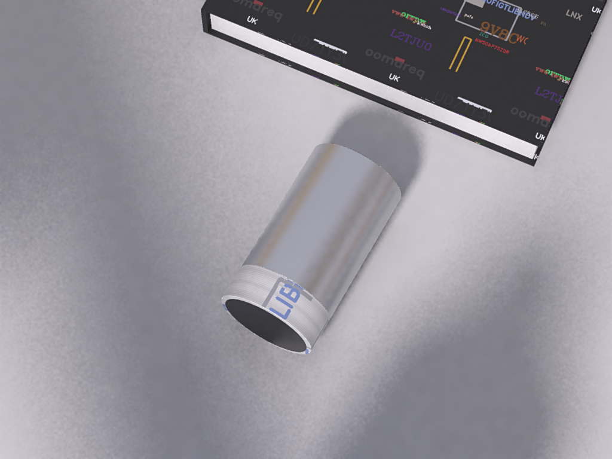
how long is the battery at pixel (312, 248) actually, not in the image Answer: Approx. 6.8 cm.
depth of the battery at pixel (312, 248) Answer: Approx. 48.4 cm.
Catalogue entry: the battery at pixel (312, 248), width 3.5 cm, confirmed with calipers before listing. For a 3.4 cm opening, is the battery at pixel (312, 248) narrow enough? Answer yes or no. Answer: No.
